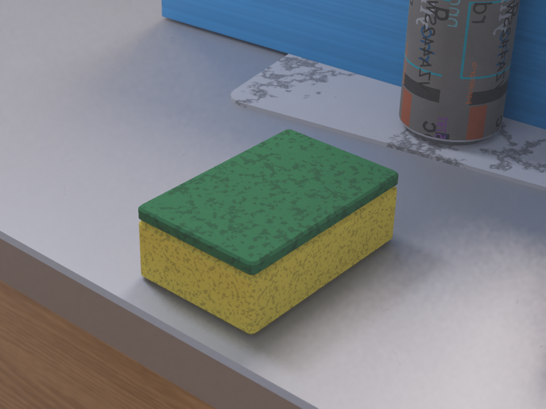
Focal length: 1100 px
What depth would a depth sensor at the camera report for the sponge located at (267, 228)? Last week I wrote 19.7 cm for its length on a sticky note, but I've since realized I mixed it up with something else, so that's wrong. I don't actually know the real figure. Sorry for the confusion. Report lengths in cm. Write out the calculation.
True size ≈ 10.8 cm
Opposite edges: (162, 287), (390, 168)
Size in the image = √((390 − 162)² + (287 − 168)²) = 257 px
Distance from the camera = focal length × true size / size in the image = 1100 × 10.8 / 257 = 46.2 cm
